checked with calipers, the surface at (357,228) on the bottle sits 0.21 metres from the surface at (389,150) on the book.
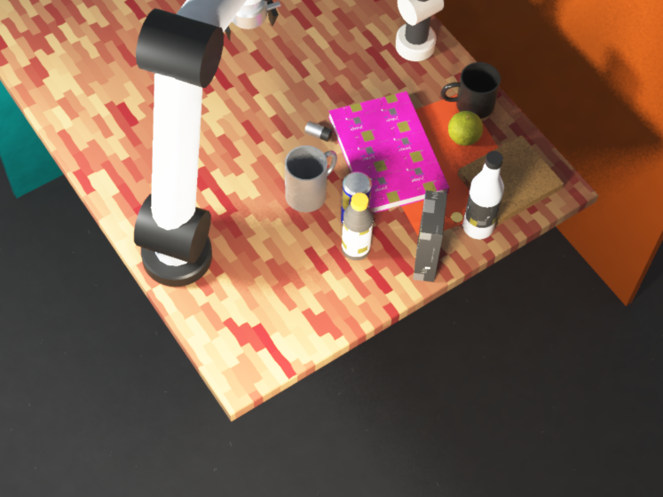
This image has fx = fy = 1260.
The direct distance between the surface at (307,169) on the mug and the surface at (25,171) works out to 0.87 metres.
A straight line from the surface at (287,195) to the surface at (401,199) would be 0.17 metres long.
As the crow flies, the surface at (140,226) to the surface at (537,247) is 1.07 metres.
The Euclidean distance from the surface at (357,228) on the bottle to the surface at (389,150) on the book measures 0.21 metres.
